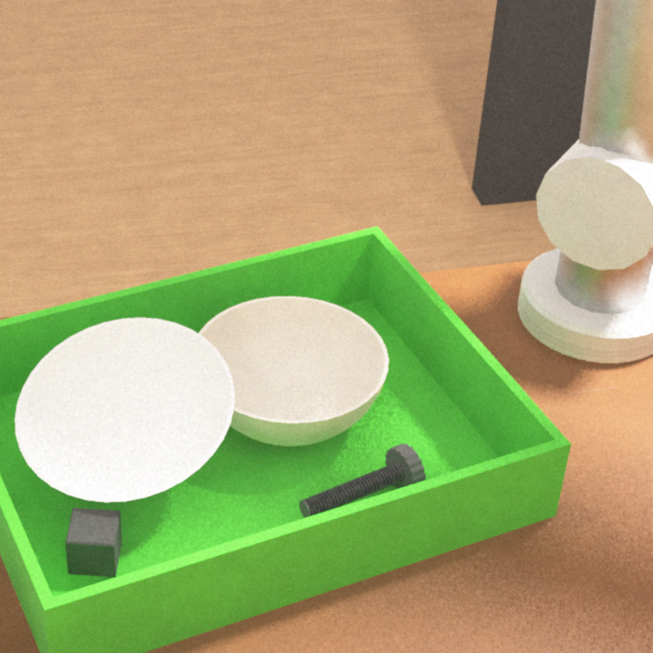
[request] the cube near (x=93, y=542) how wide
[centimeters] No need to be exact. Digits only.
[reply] 4
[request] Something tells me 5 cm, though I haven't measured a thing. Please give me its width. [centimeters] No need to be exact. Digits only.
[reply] 4
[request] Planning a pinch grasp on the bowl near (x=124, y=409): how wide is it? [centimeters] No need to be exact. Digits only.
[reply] 17
